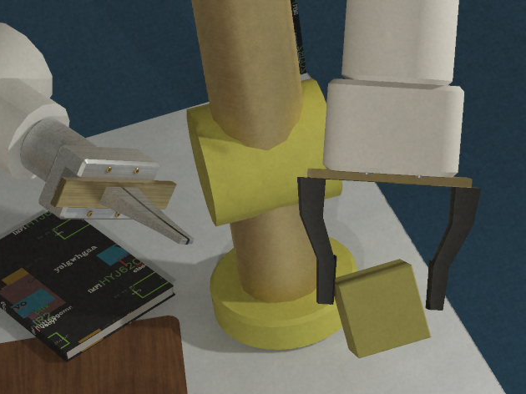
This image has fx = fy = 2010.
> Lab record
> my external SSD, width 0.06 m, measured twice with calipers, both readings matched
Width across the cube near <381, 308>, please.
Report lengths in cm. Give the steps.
Distance ≈ 129.4 cm
Endpoints: (341, 319), (419, 296)
Apparent size = √((419 − 341)² + (319 − 296)²) = 81 px
Real size = distance × apparent size ÷ focal length = 129.4 × 81 ÷ 2010 = 5.2 cm
